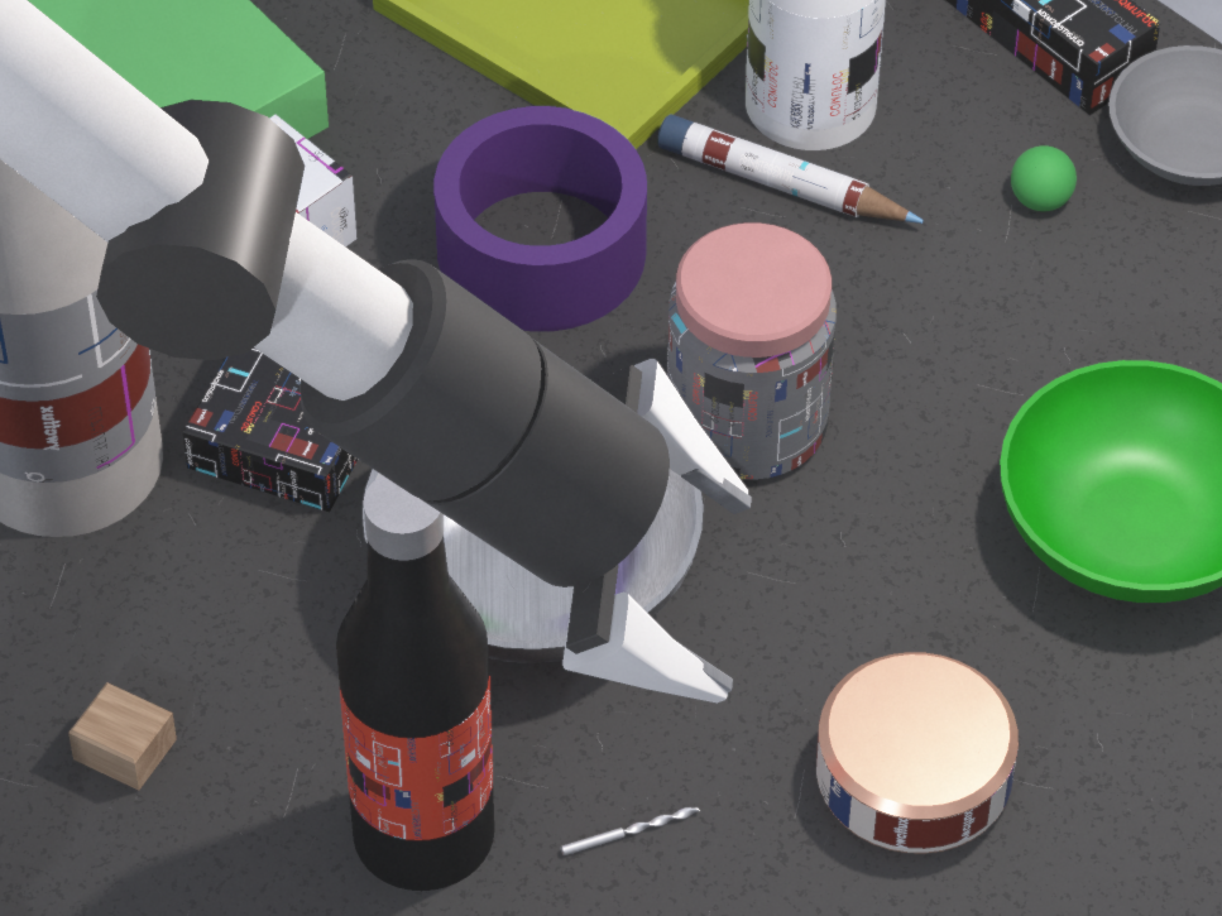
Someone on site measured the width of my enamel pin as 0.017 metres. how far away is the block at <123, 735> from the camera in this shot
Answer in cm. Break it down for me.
Physical span ~ 3.8 cm
Edges: (81, 716), (163, 755)
Span in the image = sqrt((163 - 81)**2 + (755 - 716)**2) = 91 px
Focal length ~ 3960 px
Depth = focal length * physical span / span in the image = 3960 * 3.8 / 91 = 165.4 cm
